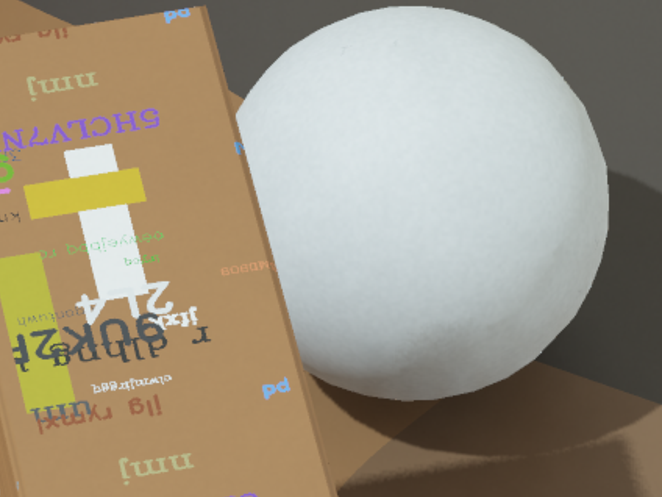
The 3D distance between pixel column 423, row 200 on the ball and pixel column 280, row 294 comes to 2.9 in.
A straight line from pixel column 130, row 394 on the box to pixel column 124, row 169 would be 1.1 in long.
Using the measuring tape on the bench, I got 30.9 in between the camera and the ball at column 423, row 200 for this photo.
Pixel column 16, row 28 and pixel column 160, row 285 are 6.2 in apart.
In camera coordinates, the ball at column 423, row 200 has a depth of 30.9 in.
